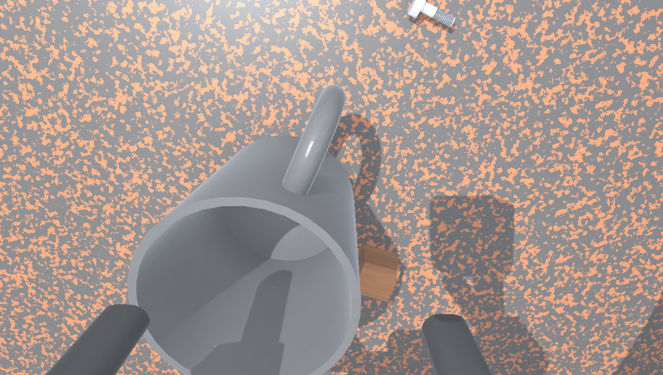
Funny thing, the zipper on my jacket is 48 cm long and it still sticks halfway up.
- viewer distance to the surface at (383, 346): 25 cm
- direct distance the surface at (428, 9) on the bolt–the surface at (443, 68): 3 cm
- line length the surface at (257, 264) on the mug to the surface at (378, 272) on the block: 6.9 cm
